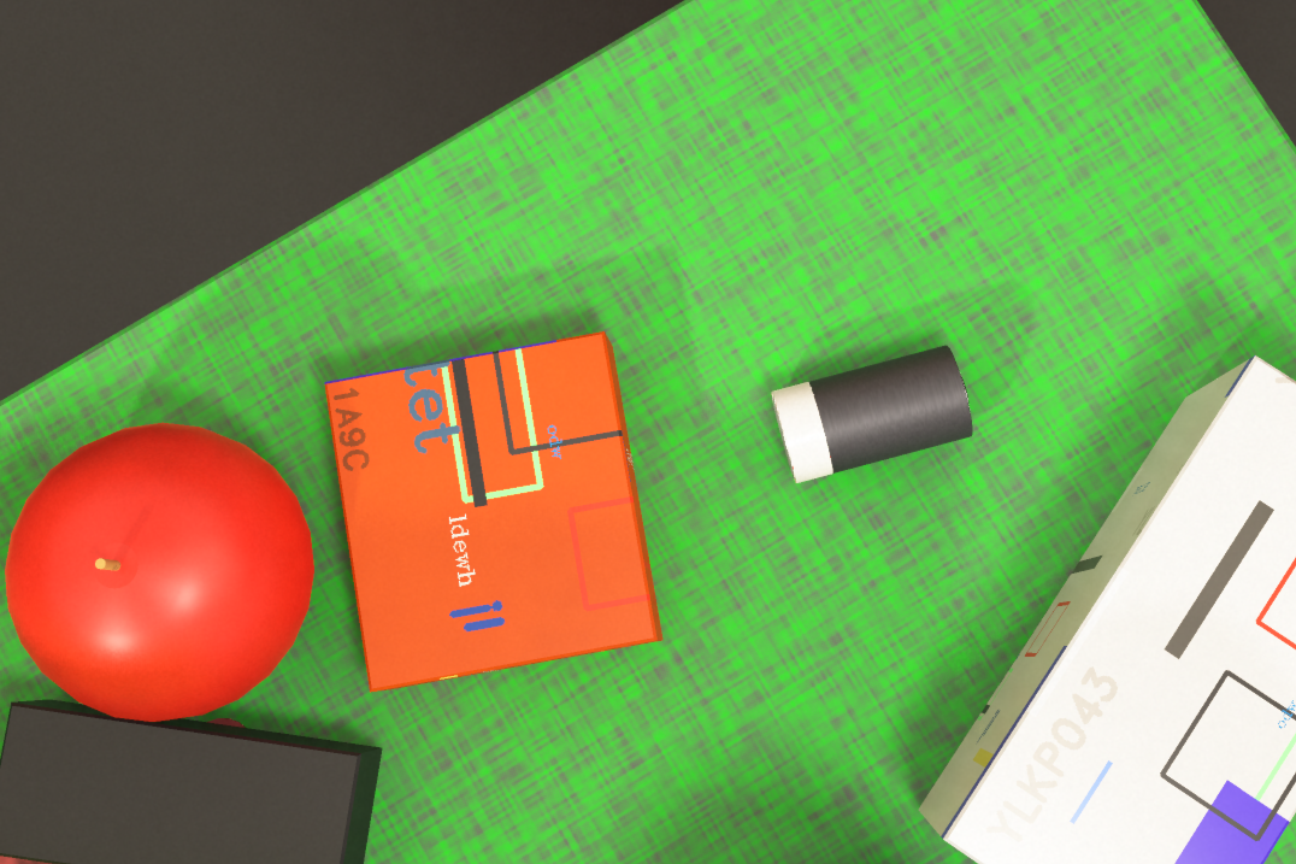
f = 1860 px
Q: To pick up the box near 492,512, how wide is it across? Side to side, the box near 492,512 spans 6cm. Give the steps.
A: Physical span = 6.0 cm, as given
So the width is 6.0 cm.
